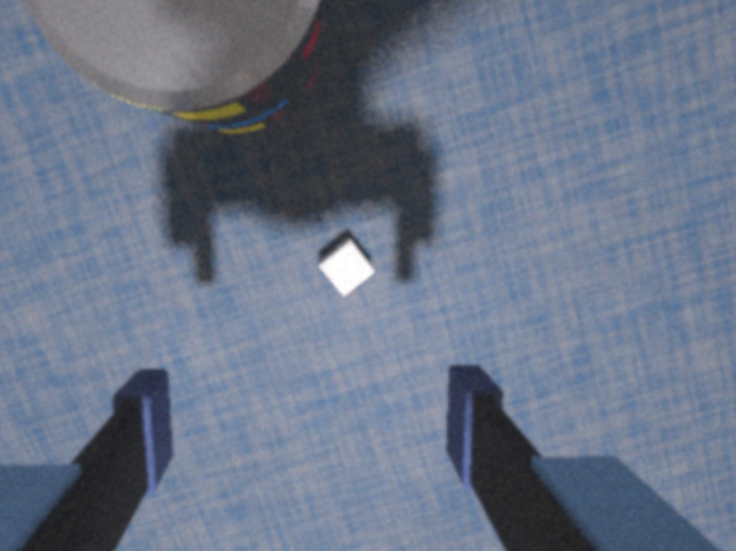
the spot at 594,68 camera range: 25.8 cm
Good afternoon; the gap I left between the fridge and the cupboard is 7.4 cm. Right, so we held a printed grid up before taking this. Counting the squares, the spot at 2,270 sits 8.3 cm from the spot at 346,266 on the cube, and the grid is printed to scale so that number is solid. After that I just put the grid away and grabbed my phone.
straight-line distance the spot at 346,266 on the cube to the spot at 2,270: 8.3 cm
